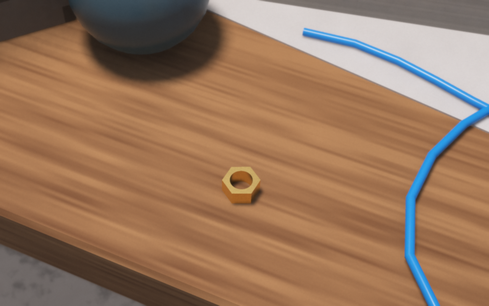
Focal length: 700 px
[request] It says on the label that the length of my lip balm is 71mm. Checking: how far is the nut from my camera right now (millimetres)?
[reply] 275mm
